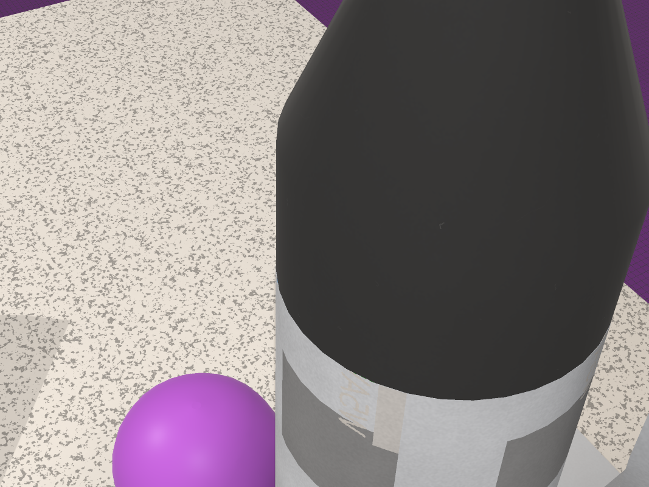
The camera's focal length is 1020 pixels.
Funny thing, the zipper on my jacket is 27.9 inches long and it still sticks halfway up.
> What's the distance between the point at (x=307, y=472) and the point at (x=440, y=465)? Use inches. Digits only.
1.5
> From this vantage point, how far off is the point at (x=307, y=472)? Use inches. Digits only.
9.5
